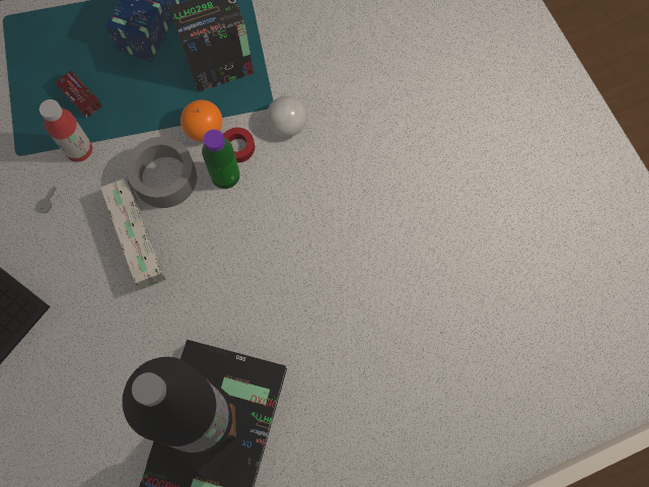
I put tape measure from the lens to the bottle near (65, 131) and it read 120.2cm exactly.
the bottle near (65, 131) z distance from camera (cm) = 120.2
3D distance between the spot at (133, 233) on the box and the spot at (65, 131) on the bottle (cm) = 18.7
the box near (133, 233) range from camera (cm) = 121.8
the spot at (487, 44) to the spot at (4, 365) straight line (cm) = 95.2
